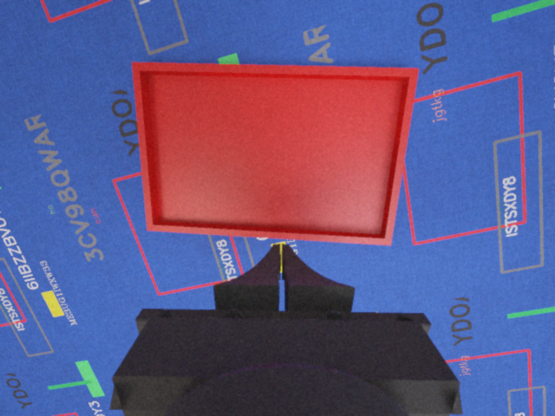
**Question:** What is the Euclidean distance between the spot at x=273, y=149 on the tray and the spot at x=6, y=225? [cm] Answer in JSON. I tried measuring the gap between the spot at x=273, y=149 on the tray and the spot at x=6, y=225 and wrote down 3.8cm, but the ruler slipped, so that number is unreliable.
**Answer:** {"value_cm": 22.2}

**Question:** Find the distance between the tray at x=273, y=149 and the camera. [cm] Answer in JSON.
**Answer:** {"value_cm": 16.5}

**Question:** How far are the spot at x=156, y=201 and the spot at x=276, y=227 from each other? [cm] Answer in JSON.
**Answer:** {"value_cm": 8.8}

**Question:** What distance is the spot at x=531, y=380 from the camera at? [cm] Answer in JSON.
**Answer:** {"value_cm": 19.7}

